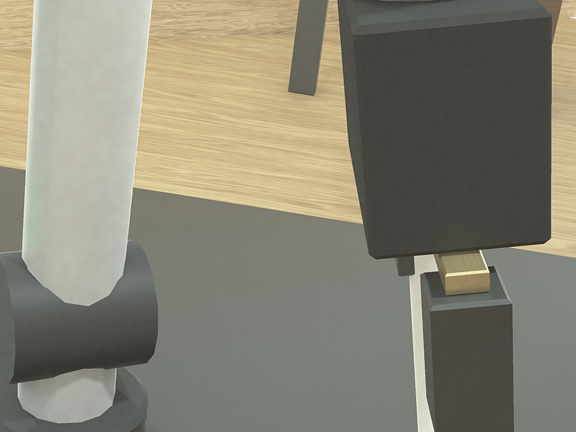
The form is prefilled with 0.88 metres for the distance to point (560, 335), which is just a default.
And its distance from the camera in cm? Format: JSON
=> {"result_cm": 103.2}
